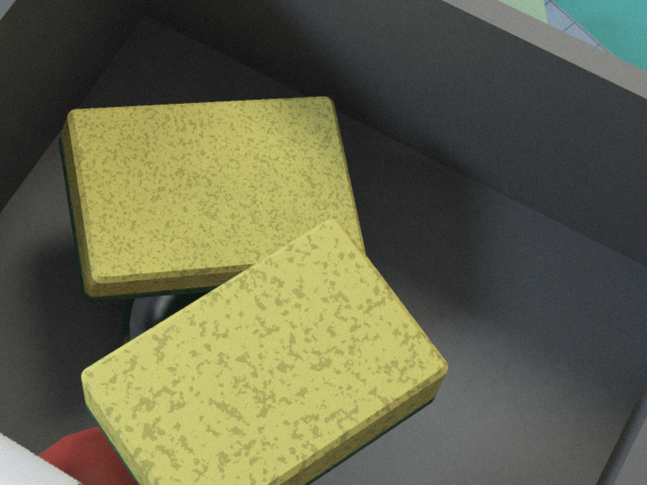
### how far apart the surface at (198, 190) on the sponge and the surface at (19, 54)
about 89 mm

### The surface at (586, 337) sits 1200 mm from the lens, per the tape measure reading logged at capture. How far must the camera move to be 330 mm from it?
870 mm

